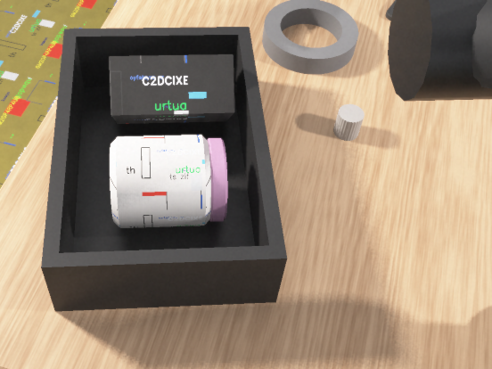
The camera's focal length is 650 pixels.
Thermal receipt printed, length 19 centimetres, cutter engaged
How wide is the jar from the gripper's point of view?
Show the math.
Distance from the camera ~ 58.0 cm
Opposite edges: (109, 182), (226, 179)
Apparent size = sqrt((226 - 109)**2 + (182 - 179)**2) = 117 px
True size = distance from the camera * apparent size / focal length = 58.0 * 117 / 650 = 10.4 cm
